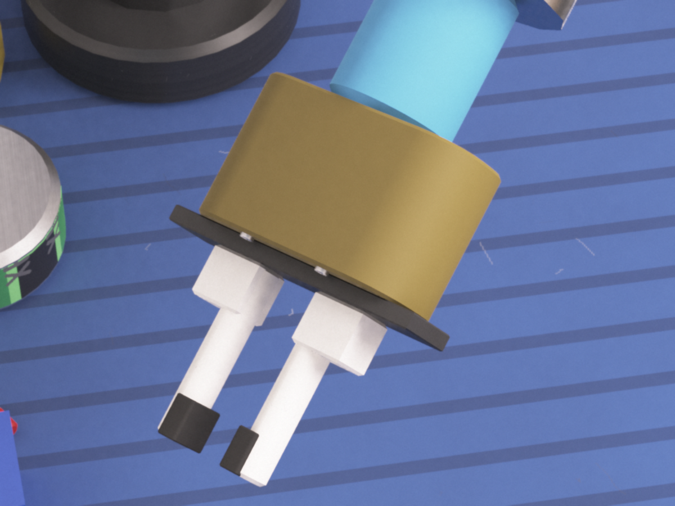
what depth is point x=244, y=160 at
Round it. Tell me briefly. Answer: Around 0.85 m.
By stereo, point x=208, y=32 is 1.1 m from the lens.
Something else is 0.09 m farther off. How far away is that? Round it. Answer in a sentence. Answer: That comes to 1.19 m.
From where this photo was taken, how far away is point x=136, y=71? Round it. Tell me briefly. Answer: Depth: 1.1 m.
